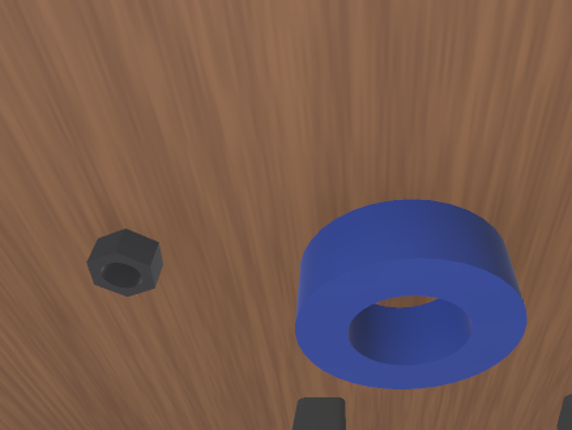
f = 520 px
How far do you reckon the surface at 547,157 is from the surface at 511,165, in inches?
Roughly 0.3 in.
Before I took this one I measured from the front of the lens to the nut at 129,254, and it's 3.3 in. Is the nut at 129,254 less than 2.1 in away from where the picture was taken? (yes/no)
No
